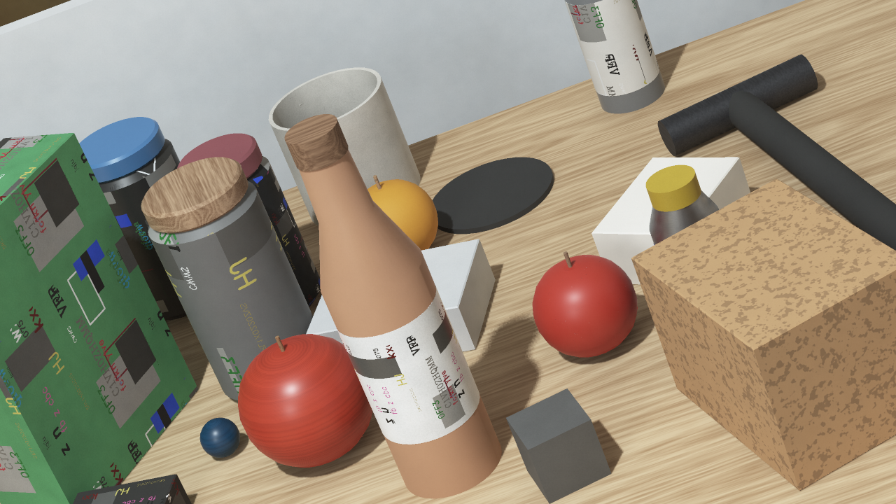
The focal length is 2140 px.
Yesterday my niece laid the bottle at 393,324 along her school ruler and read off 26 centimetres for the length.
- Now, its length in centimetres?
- 26 centimetres
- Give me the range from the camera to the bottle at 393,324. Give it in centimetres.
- ~128.4 centimetres
